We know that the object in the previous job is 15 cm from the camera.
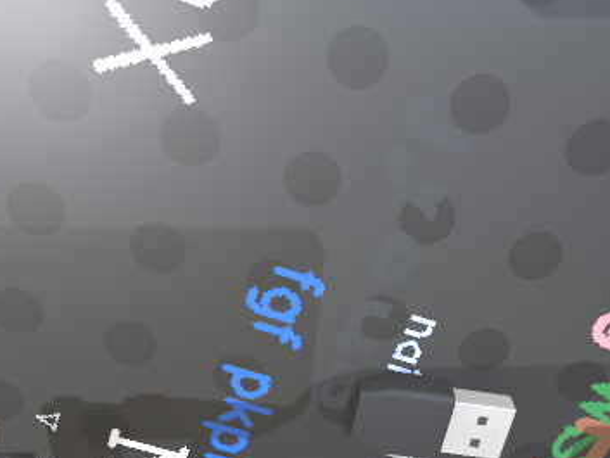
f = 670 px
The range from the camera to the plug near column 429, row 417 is 12 cm.
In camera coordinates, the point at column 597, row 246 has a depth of 11 cm.
